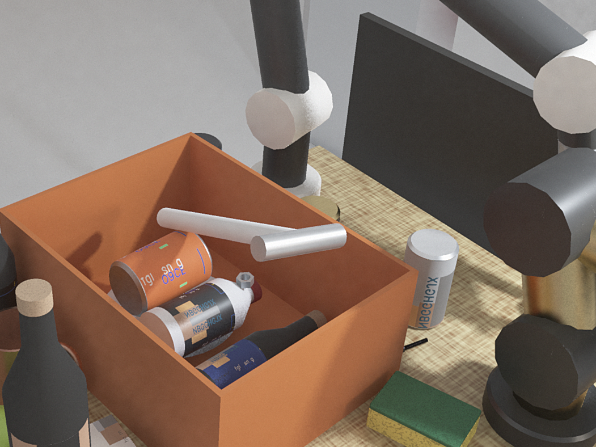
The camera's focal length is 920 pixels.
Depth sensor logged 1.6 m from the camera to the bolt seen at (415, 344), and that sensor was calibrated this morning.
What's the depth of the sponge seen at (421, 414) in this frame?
It's 1.41 m away.

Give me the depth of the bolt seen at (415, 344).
It's 1.6 m away.

